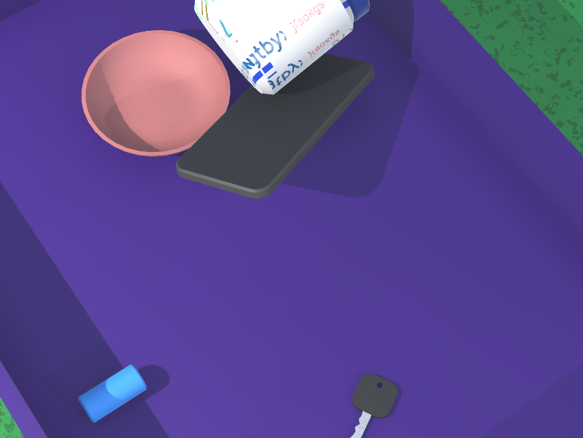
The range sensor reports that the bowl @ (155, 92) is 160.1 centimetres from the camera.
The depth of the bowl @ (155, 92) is 160.1 centimetres.
